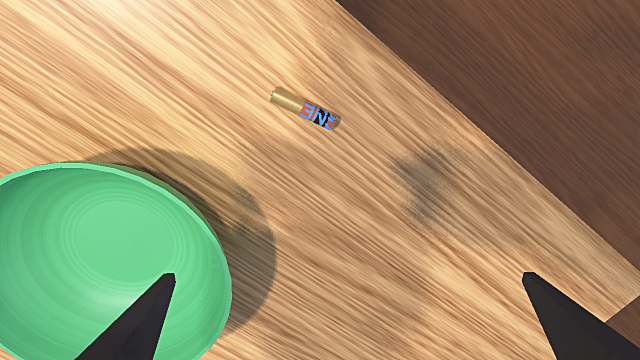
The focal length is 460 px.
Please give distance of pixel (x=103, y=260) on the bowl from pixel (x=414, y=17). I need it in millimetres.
approximately 893 mm

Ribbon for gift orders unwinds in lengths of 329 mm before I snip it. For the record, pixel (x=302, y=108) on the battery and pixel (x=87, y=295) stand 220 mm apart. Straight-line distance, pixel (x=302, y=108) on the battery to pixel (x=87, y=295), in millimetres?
220 mm

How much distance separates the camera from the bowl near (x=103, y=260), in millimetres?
approximately 344 mm

